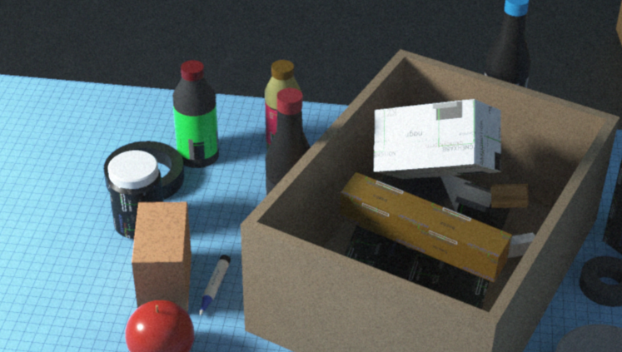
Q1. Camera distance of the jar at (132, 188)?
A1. about 142 cm

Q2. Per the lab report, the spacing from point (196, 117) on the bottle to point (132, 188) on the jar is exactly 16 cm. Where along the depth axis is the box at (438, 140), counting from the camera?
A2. about 128 cm

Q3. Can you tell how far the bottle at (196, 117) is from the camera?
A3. about 150 cm

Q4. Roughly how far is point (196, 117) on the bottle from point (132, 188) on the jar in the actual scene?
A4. 16 cm

